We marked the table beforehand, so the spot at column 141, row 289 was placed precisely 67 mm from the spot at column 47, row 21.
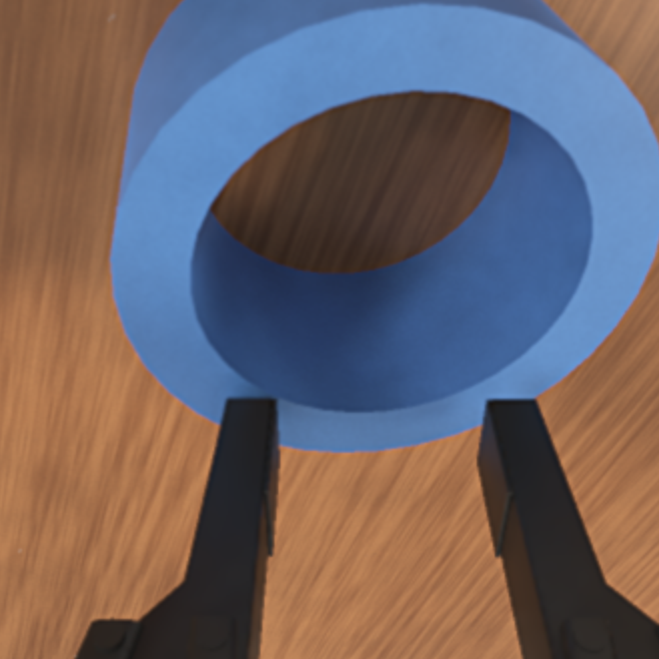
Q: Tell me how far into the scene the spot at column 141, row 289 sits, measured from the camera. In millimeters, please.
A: 153
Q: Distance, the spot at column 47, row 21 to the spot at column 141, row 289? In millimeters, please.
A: 67
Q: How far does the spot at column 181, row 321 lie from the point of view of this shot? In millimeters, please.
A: 160
